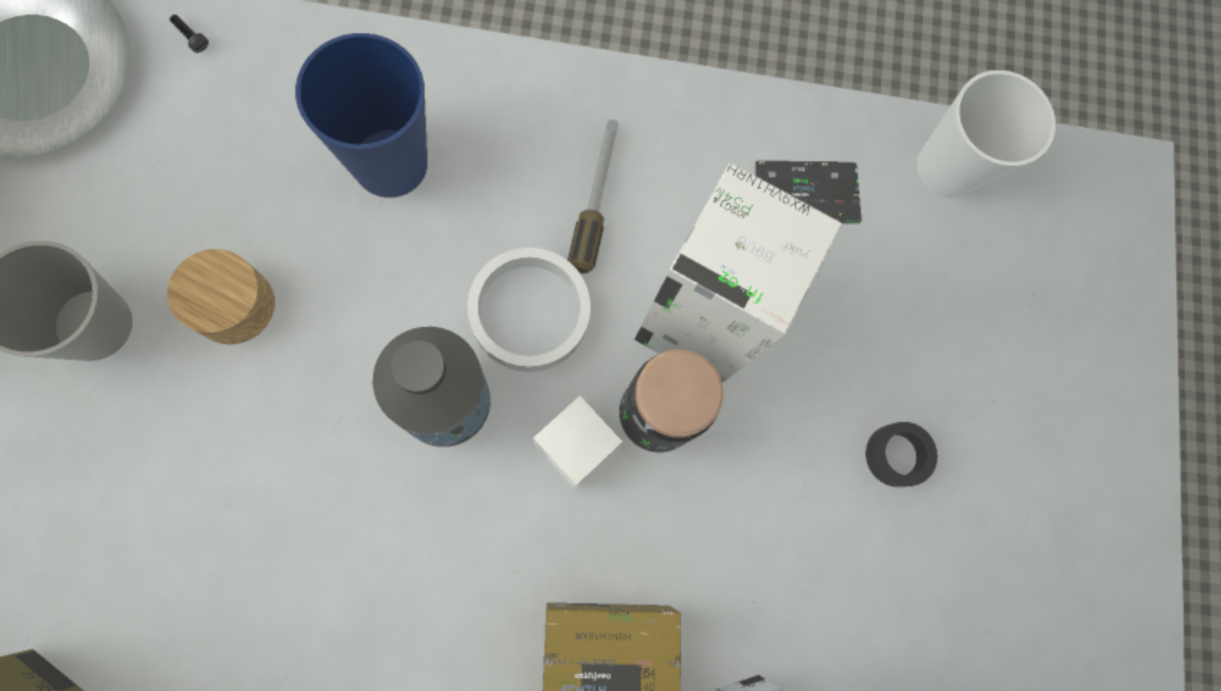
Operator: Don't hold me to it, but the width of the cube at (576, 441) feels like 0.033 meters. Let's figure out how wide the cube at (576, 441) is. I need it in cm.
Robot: approx. 4.5 centimetres
